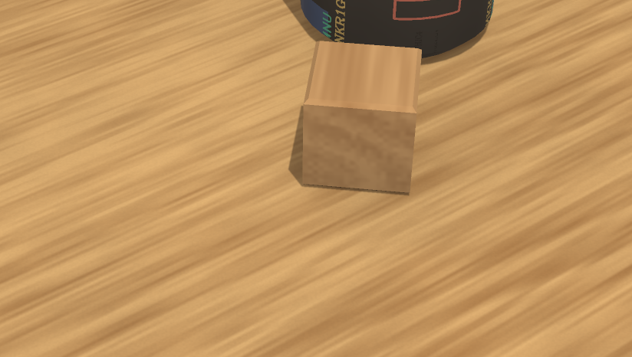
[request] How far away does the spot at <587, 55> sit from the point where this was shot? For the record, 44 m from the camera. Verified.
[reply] That 44 m doesn't fit this picture. I'd estimate 44.1 cm.
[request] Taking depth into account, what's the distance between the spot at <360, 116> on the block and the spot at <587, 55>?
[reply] 11.8 cm
